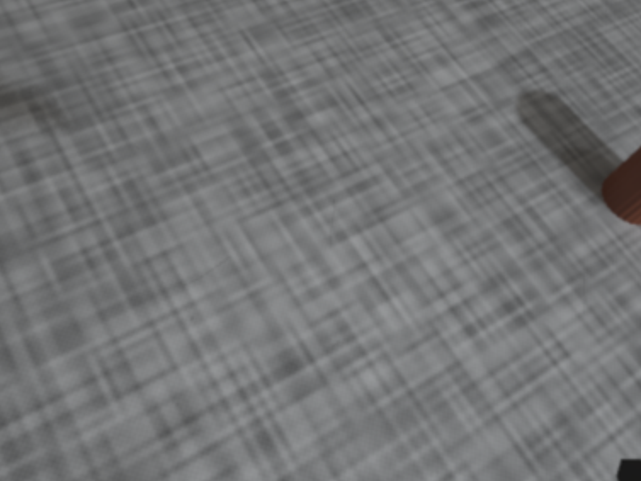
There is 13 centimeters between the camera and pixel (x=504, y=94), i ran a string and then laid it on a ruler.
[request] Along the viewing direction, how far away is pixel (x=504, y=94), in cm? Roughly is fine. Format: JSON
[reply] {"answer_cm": 13}
